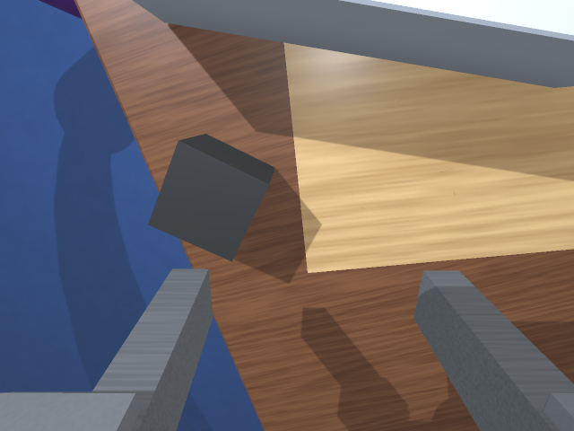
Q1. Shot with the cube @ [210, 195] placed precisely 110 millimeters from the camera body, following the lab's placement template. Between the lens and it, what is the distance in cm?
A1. 11 cm

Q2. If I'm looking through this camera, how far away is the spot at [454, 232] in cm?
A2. 14.9 cm

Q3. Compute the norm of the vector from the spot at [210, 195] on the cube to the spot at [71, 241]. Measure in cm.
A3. 114.4 cm

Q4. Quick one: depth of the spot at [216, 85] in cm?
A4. 13 cm

